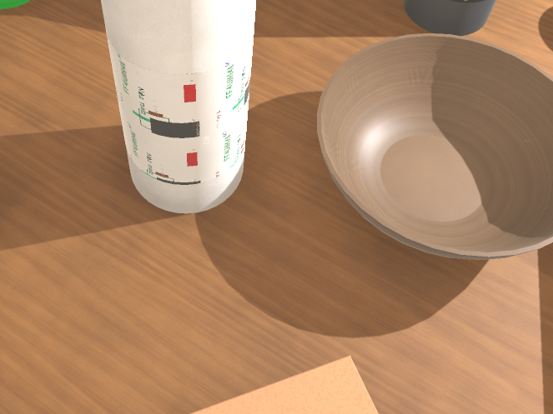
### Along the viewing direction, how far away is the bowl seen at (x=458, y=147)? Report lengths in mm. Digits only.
543

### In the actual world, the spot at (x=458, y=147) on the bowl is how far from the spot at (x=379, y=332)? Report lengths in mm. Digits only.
168

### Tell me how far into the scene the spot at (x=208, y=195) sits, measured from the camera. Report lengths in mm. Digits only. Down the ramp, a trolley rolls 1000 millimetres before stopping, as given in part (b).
482

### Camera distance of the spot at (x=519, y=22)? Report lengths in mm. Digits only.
625

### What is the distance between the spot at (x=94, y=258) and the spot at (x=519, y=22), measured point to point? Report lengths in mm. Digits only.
430

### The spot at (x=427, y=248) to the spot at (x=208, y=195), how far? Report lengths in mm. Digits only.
152

